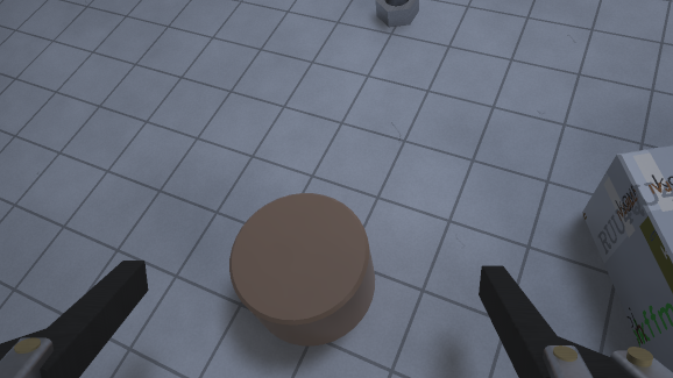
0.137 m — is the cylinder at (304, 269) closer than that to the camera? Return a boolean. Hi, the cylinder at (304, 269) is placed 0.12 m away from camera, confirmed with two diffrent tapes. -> True
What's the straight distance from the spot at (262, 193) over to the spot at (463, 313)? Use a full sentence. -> A string stretched from the spot at (262, 193) to the spot at (463, 313) would measure 0.072 m.
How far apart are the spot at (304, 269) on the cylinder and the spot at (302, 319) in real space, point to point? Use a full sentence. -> The vector from the spot at (304, 269) on the cylinder to the spot at (302, 319) has a length of 0.012 m.
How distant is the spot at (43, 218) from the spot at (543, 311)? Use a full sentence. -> As the crow flies, the spot at (543, 311) to the spot at (43, 218) is 0.157 m.
